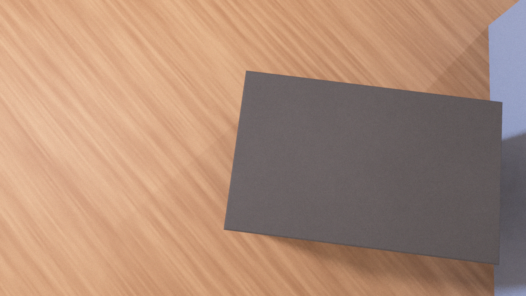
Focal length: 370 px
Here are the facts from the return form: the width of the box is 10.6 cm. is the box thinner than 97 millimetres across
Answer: Nope
